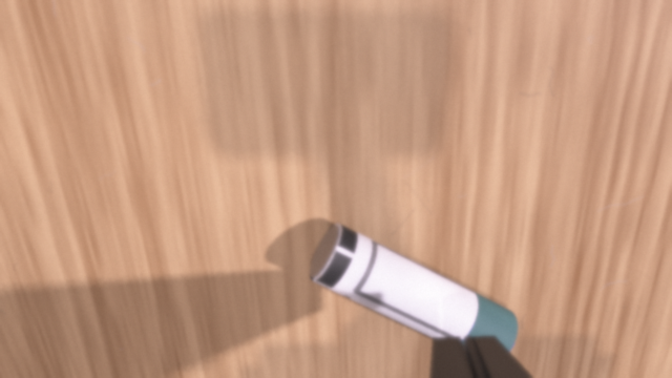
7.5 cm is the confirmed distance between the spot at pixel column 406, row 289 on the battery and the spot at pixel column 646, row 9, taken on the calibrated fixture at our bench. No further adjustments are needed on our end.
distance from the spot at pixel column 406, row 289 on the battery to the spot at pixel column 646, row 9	7.5 cm.
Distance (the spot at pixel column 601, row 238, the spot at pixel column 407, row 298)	5 cm.
